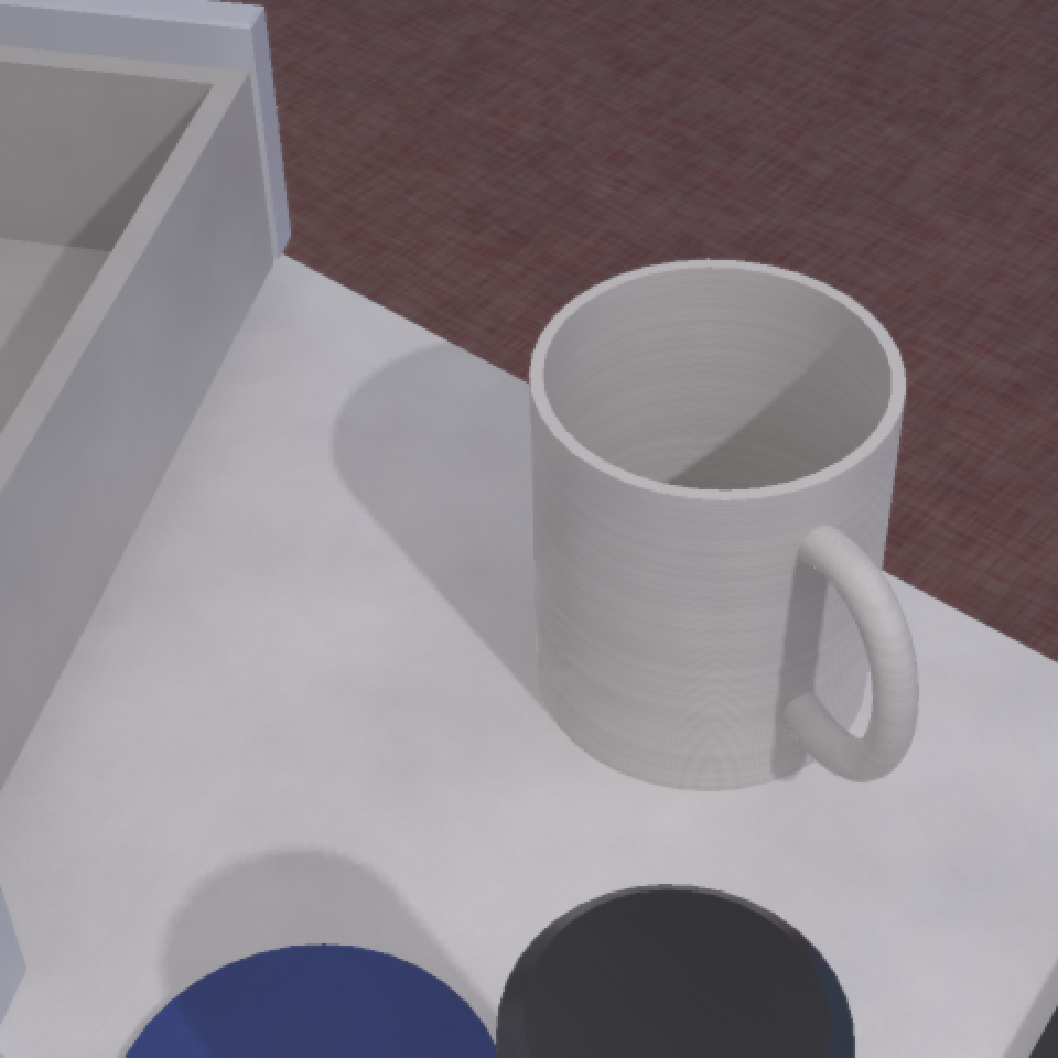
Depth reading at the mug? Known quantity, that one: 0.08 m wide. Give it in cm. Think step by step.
True span ≈ 8.0 cm (your figure)
Edges: (535, 533), (887, 517)
Apparent span = √((887 − 535)² + (533 − 517)²) = 352 px
Focal length ≈ 2140 px
Distance from the camera = focal length × true span / apparent span = 2140 × 8.0 / 352 = 48.6 cm
